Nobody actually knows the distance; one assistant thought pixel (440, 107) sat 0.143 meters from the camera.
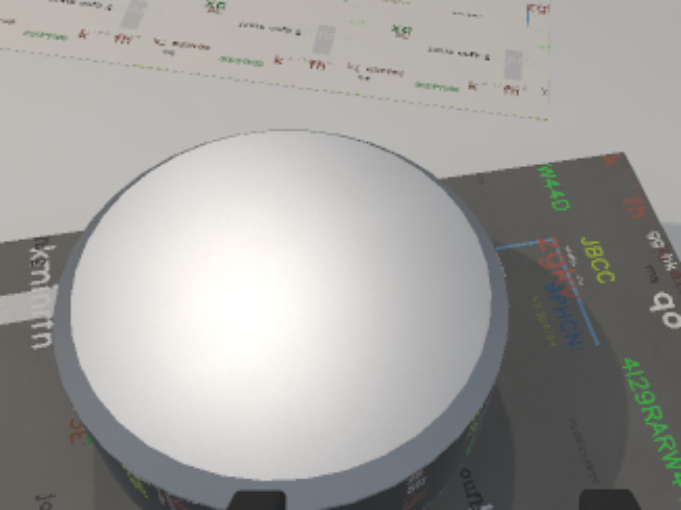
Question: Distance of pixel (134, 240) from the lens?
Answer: around 0.167 meters

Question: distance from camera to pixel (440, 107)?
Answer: around 0.281 meters

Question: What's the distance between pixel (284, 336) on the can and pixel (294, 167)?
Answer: around 0.04 meters

